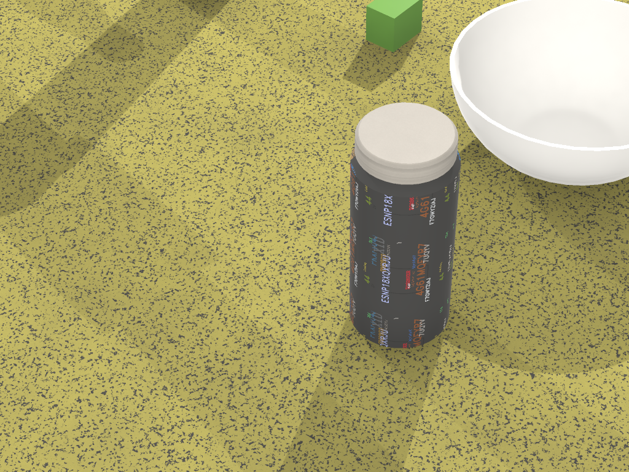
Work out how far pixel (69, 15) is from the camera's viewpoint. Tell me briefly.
Looks like 1.094 m.

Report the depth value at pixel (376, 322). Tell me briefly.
Estimated at 0.816 m.

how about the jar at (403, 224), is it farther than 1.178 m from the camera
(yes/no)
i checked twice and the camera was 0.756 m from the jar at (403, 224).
no

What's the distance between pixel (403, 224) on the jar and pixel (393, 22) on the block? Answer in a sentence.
I get 0.318 m.

